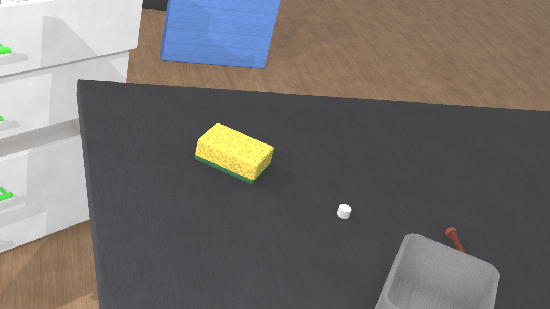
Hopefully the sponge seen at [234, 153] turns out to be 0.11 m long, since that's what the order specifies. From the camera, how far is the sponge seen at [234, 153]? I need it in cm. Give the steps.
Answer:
Physical span ≈ 10.2 cm
Opposite edges: (199, 138), (267, 168)
Span in the image = √((267 - 199)² + (168 - 138)²) = 74 px
Focal length ≈ 750 px
Distance = focal length · physical span / span in the image = 750 · 10.2 / 74 = 103.4 cm
